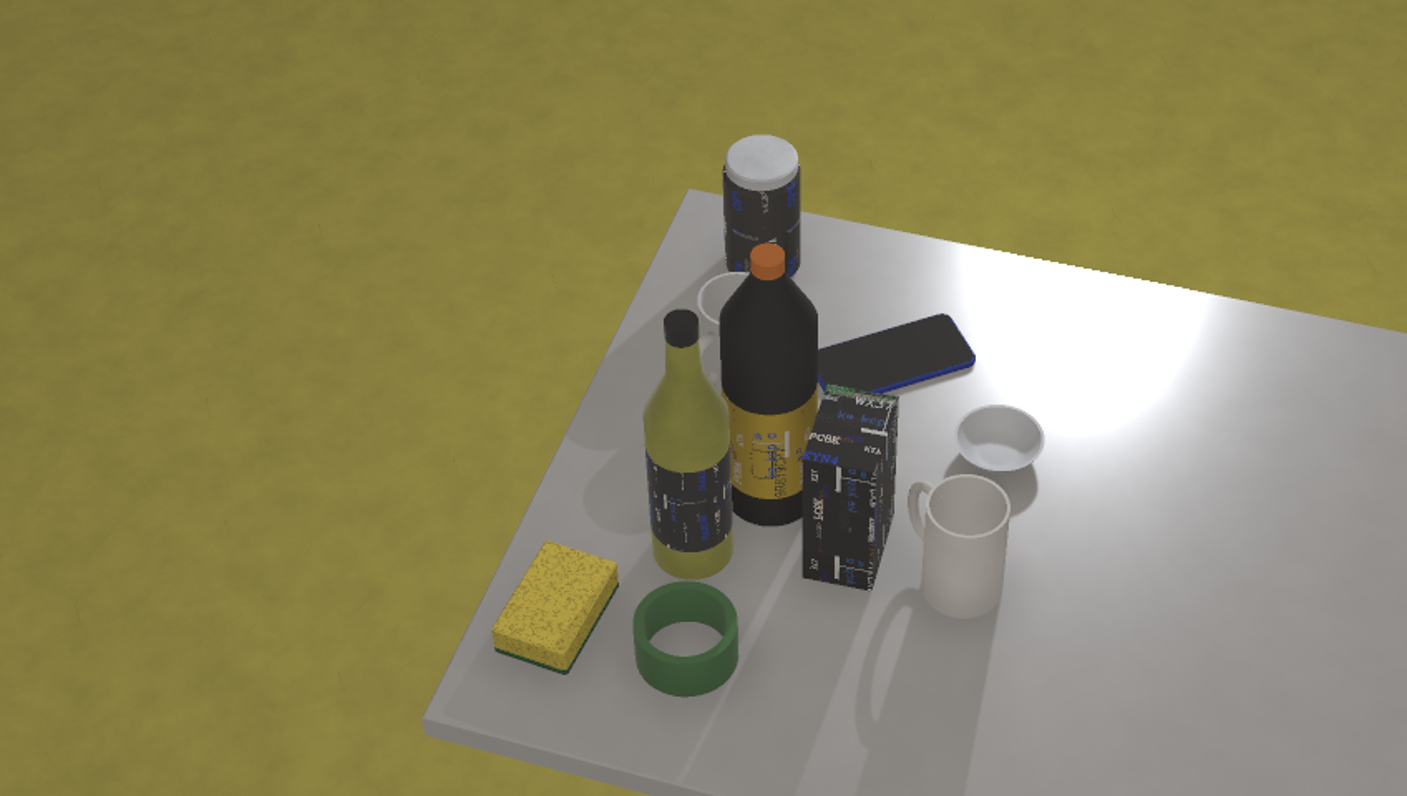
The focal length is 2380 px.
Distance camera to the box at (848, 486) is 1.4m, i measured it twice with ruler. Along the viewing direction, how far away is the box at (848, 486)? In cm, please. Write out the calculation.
Distance ≈ 140.0 cm, as given
So the depth is 140.0 cm.
